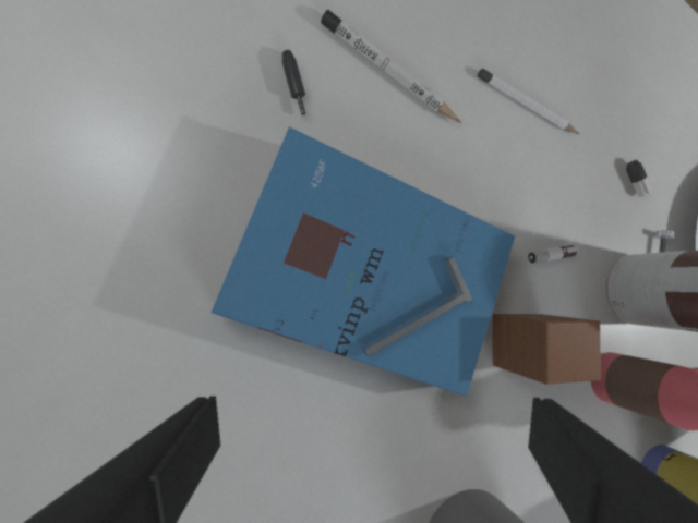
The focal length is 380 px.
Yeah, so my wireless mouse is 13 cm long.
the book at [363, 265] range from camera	24.9 cm
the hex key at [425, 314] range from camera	25.2 cm
